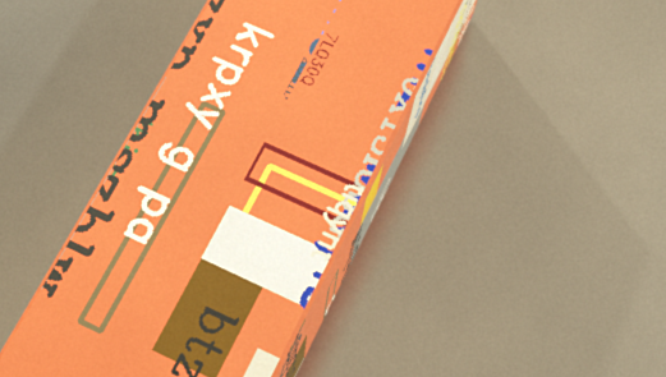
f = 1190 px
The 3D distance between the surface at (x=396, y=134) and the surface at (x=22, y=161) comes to 9 cm.
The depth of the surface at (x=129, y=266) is 21.9 cm.
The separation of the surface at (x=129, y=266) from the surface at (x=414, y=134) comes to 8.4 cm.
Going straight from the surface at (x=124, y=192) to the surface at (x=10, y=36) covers 7.6 cm.
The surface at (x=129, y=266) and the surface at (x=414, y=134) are 8.4 cm apart.
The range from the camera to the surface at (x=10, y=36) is 27.8 cm.
